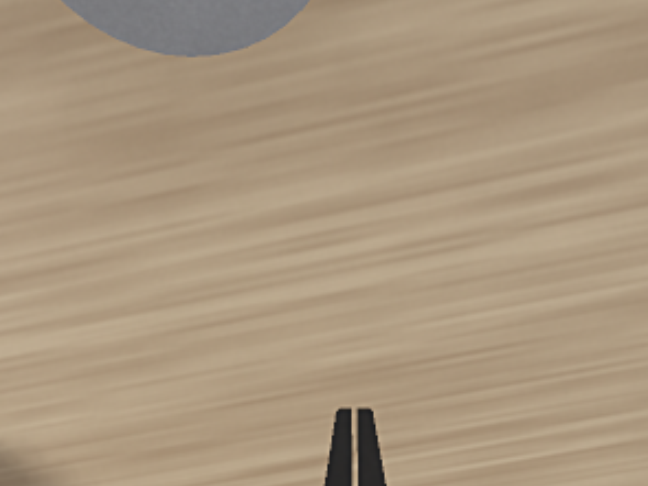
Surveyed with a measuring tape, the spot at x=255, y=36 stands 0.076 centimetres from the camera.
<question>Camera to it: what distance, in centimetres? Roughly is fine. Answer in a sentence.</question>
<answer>It looks closer to 10 centimetres, so I'd double-check that 0.076 centimetres.</answer>
